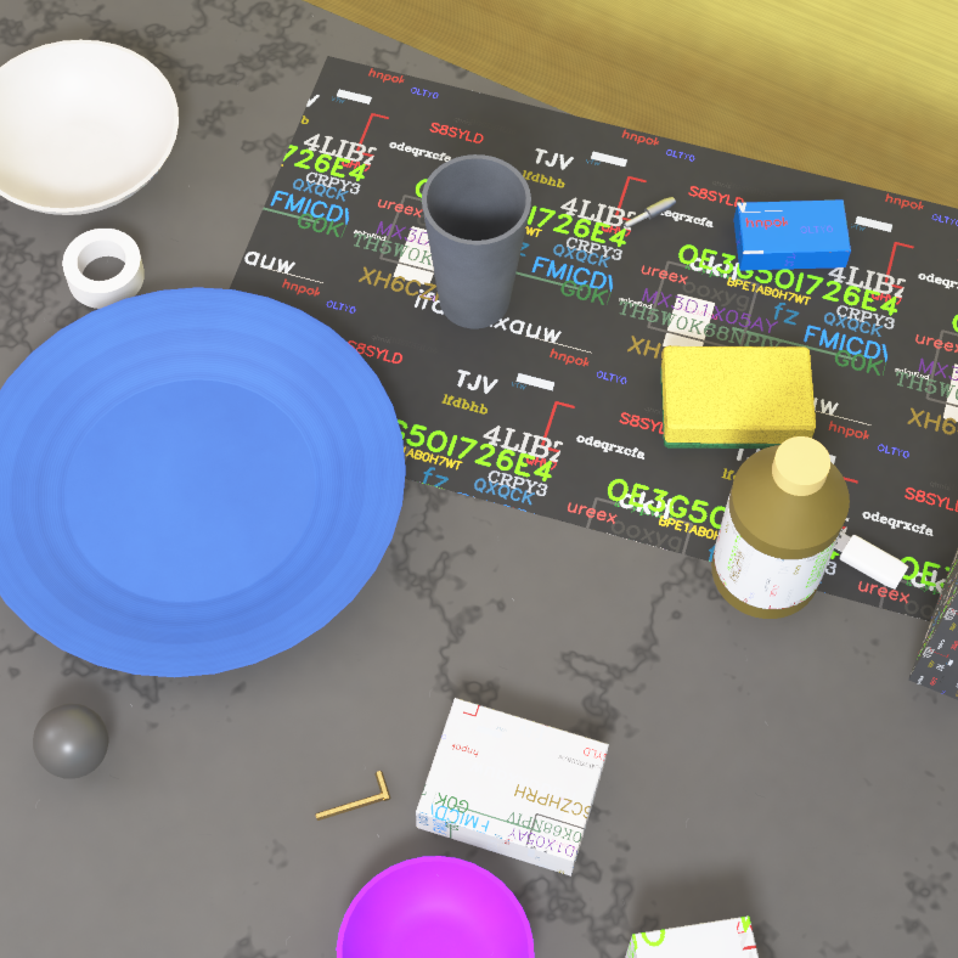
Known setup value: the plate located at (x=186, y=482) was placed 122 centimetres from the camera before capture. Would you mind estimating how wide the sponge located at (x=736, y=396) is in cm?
6.5 cm

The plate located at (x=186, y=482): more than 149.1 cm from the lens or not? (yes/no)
no

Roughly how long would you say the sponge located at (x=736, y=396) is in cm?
9.4 cm end to end.

